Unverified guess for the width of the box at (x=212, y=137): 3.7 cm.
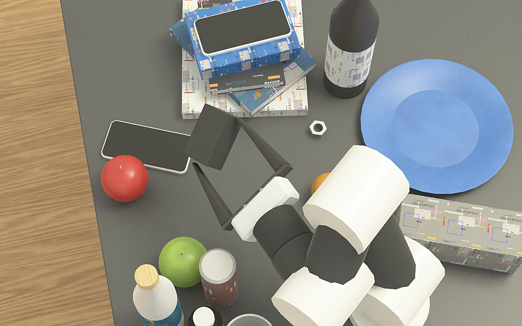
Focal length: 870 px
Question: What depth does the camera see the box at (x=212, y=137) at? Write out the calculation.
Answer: Physical size ≈ 6.1 cm
Edges: (193, 128), (232, 146)
Size in the image = sqrt((232 - 193)^2 + (146 - 128)^2) = 43 px
Distance = focal length * physical size / size in the image = 870 * 6.1 / 43 = 123.4 cm
